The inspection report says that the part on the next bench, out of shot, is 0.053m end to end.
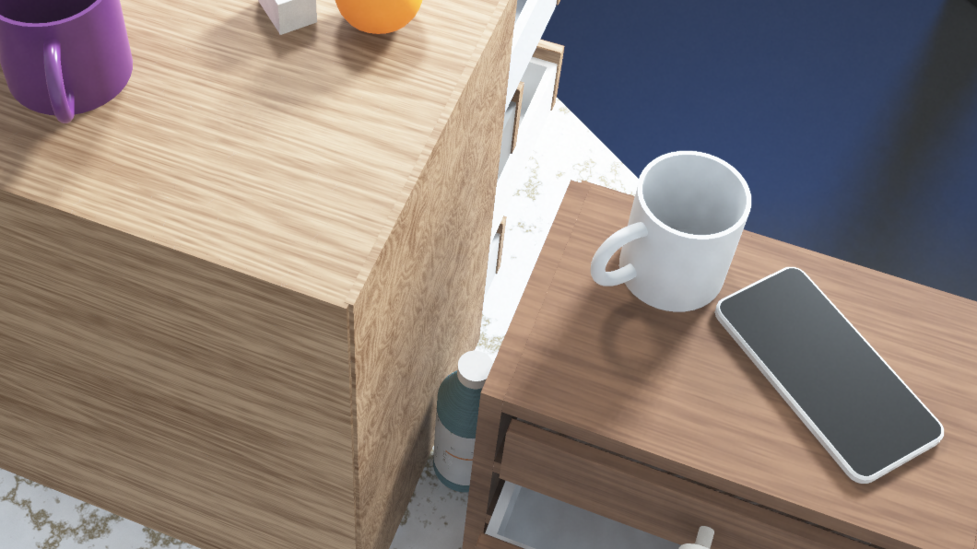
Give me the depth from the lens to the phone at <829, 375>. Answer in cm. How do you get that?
Actual size ≈ 15.4 cm
Edges: (755, 283), (904, 462)
Size in pixels = √((904 − 755)² + (462 − 283)²) = 233 px
Focal length ≈ 1320 px
Distance from the camera = focal length × actual size / size in pixels = 1320 × 15.4 / 233 = 87.2 cm
